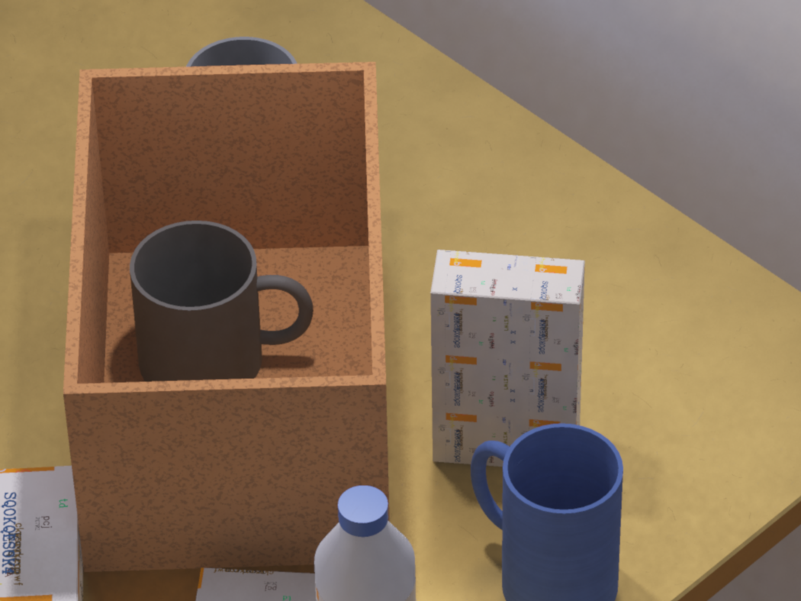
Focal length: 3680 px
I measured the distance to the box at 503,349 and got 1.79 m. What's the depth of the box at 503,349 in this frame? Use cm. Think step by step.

Depth = 179.0 cm (from the question)
Answer: 179.0 cm
